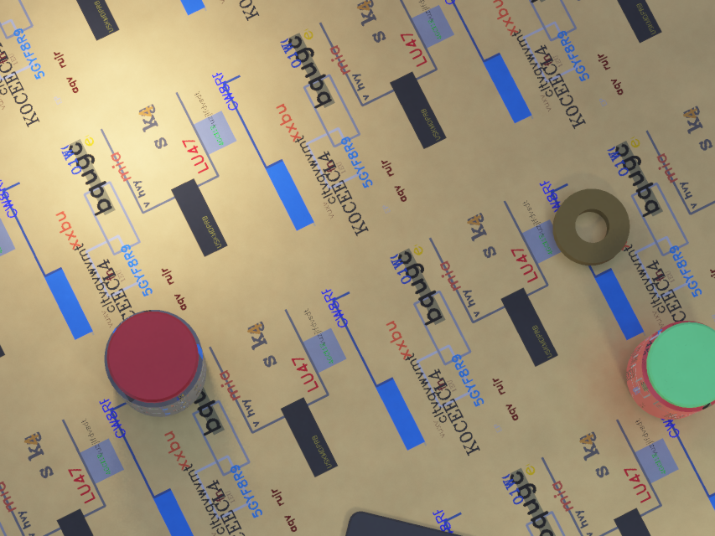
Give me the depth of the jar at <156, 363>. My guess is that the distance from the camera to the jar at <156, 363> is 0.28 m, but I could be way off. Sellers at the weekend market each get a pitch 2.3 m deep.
2.18 m.
